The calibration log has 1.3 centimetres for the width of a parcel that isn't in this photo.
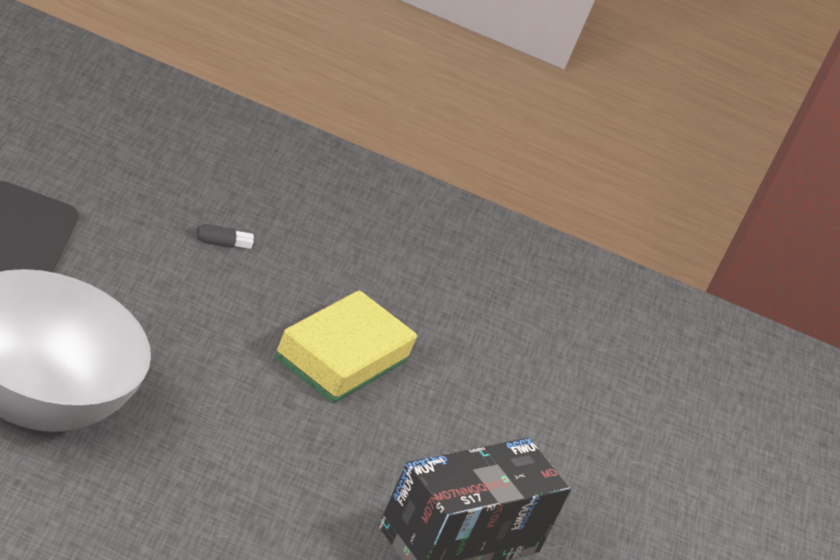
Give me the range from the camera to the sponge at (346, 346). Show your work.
True size ≈ 7.0 cm
Opposite edges: (324, 309), (367, 383)
Apparent size = sqrt((367 - 324)^2 + (383 - 309)^2) = 86 px
Focal length ≈ 2510 px
Distance from the camera = focal length * true size / apparent size = 2510 * 7.0 / 86 = 204.3 cm
